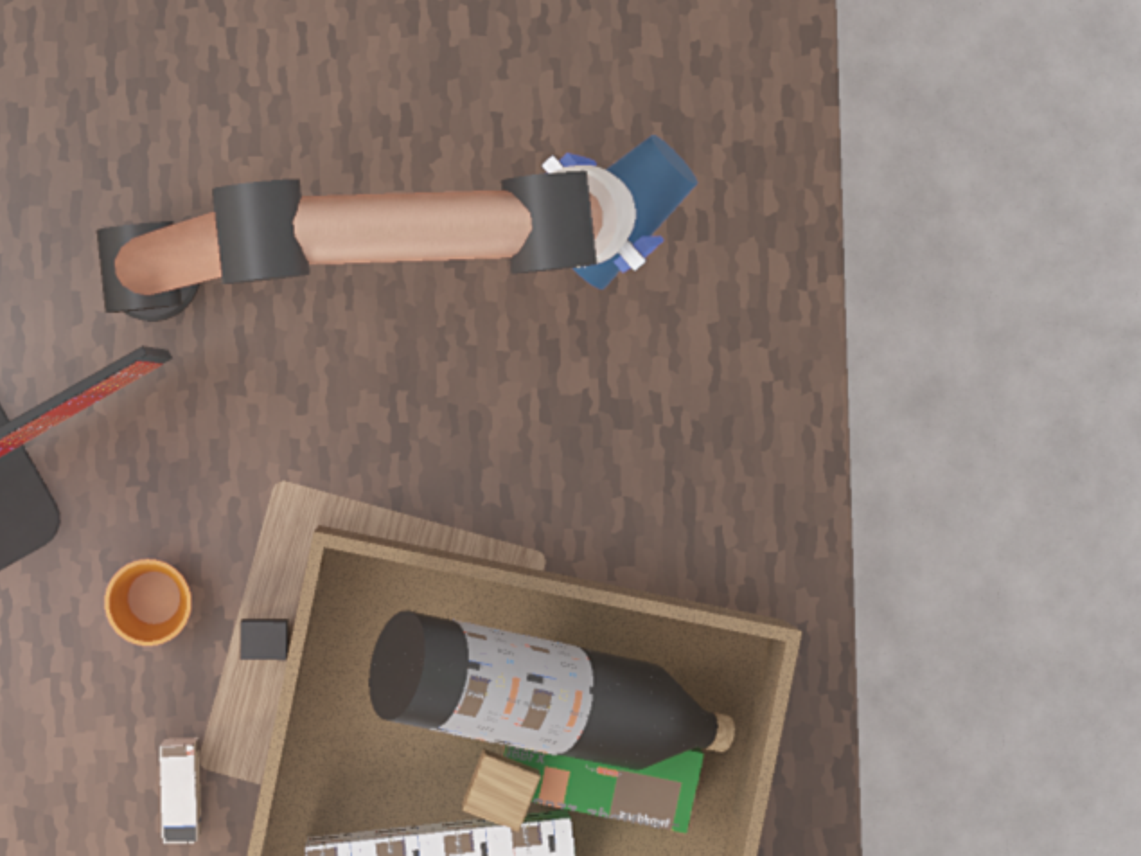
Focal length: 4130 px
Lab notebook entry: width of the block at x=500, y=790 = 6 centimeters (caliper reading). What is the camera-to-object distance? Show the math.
Actual span ≈ 6.0 cm (from the question)
Edges: (471, 778), (528, 800)
Apparent span = √((528 − 471)² + (800 − 778)²) = 61 px
Distance = focal length × actual span ÷ apparent span = 4130 × 6.0 ÷ 61 = 406.2 cm
